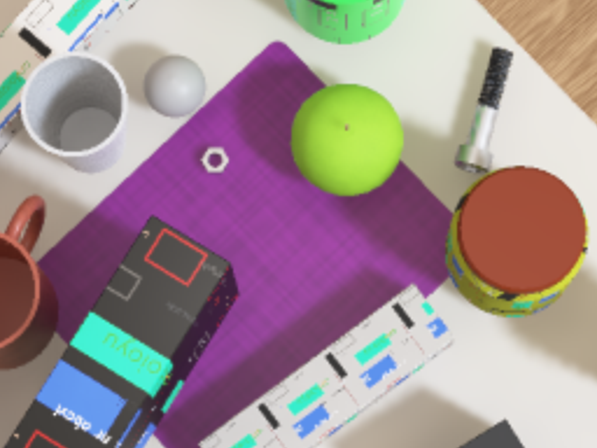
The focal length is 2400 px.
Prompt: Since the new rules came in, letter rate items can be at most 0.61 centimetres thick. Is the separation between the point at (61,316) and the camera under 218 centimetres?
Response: yes

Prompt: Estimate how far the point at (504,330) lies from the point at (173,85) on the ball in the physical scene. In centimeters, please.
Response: 28

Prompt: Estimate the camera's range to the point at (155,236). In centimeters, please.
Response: 149

